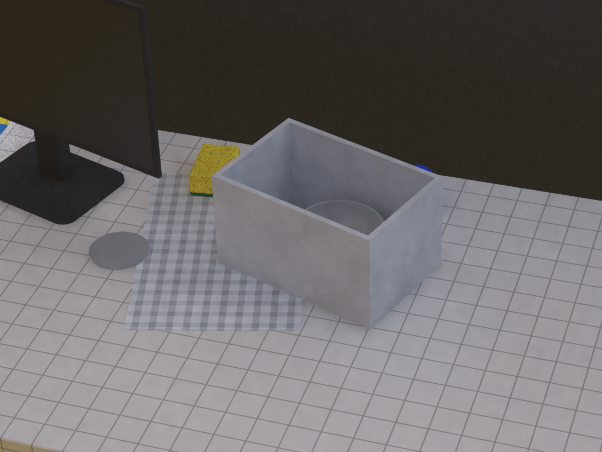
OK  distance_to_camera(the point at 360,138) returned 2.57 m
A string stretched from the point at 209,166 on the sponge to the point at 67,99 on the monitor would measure 0.21 m.
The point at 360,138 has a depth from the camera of 2.57 m.
